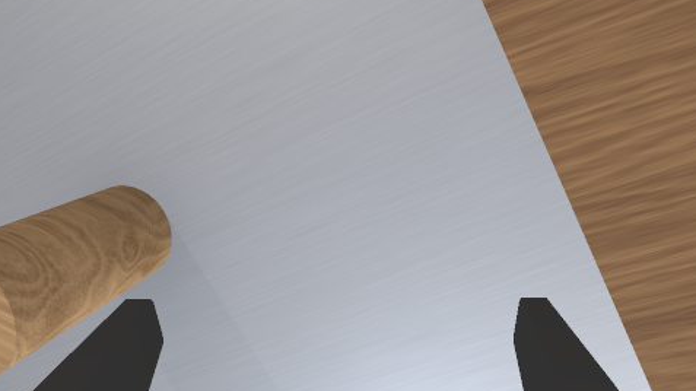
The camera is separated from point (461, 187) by 19.9 cm.
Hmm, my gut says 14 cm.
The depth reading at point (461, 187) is 19.9 cm.
